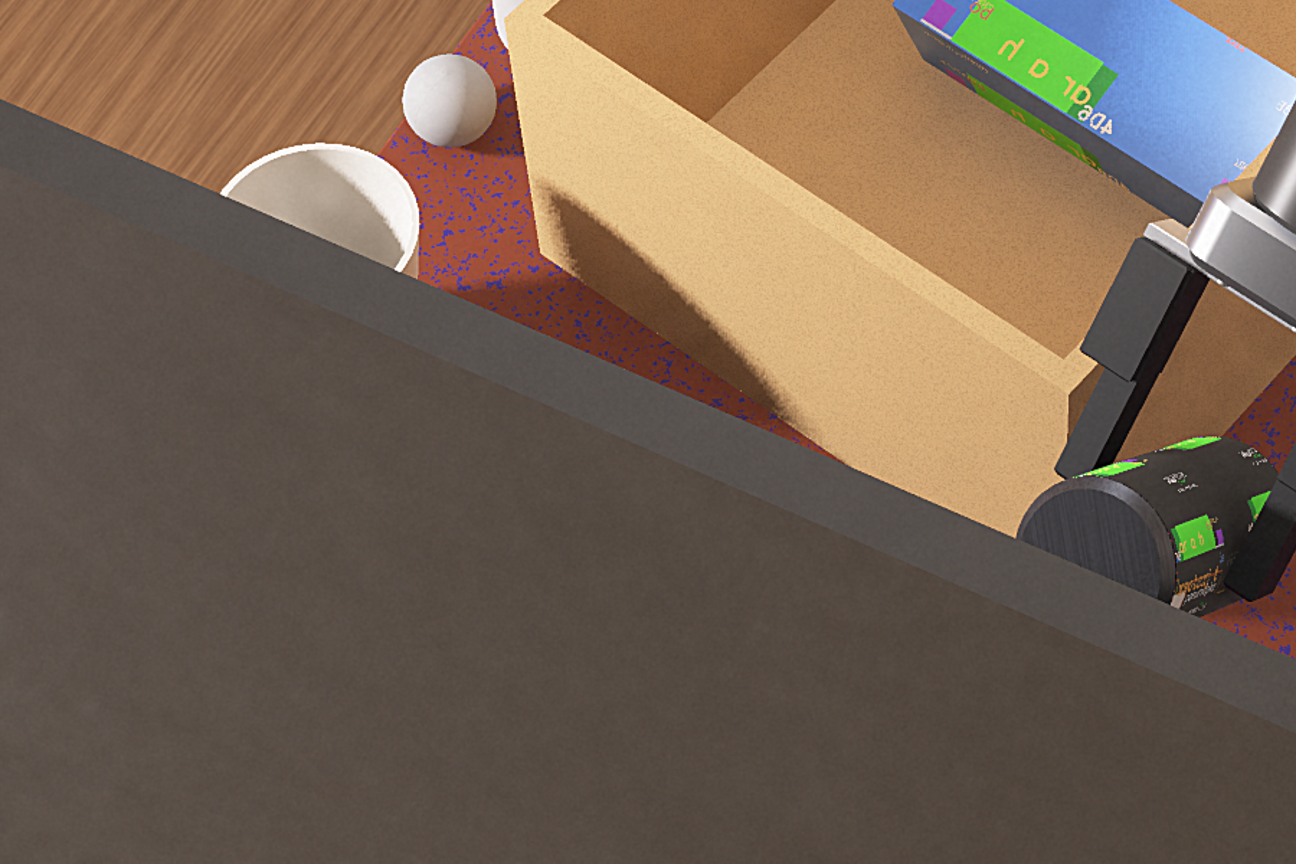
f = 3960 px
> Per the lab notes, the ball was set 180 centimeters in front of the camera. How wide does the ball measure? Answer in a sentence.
Edge to edge, the ball spans 4 centimeters.
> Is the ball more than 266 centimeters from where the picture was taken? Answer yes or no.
no
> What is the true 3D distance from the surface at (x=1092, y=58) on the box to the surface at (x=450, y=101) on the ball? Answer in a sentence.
Going straight from the surface at (x=1092, y=58) on the box to the surface at (x=450, y=101) on the ball covers 29 centimeters.
